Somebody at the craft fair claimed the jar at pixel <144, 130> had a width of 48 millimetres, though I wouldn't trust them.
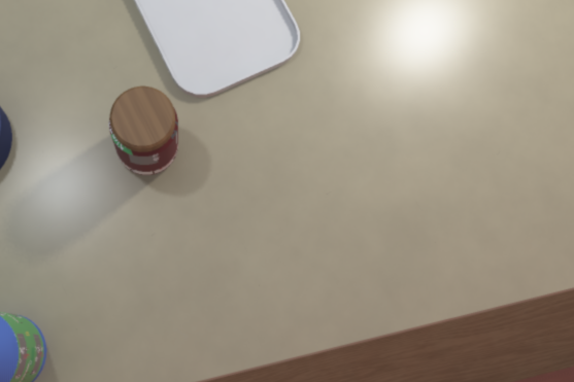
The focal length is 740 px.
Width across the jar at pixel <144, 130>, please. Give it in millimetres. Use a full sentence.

Measured across, the jar at pixel <144, 130> comes to 57 mm.

